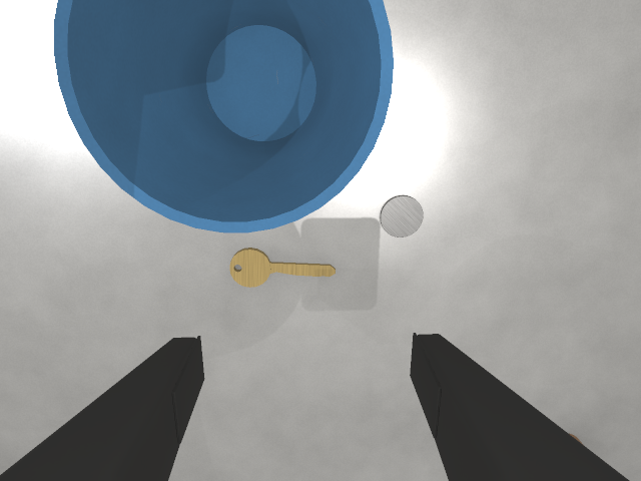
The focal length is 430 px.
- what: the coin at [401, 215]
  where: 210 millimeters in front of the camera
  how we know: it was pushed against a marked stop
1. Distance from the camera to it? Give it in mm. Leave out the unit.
210
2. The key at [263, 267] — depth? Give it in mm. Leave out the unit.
214
